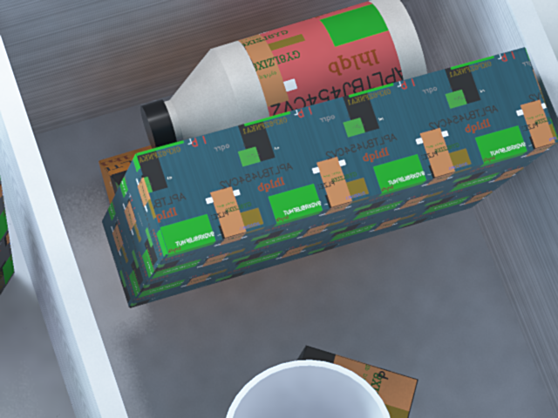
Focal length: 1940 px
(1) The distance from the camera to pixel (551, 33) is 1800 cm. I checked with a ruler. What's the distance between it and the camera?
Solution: 1800 cm can't be right. It looks like about 132.7 cm.
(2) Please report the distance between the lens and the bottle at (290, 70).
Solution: 112.5 cm
